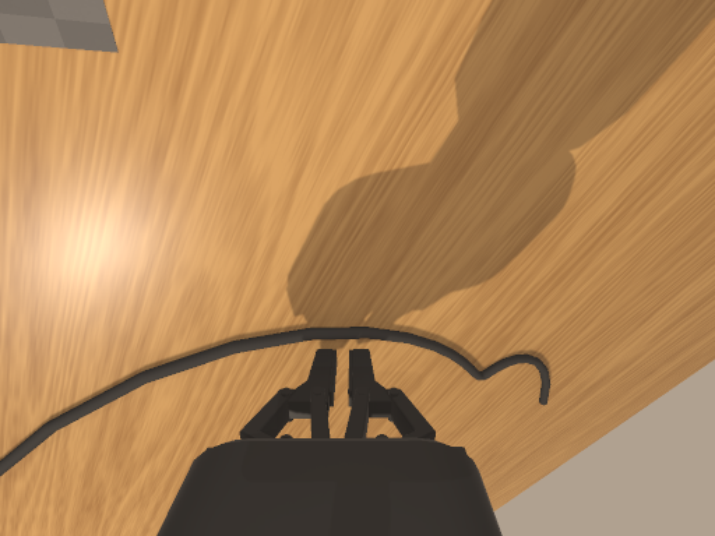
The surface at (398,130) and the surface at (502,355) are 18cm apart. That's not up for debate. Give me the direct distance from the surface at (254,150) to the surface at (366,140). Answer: 4cm.
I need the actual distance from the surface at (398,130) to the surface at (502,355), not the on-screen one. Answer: 18cm.
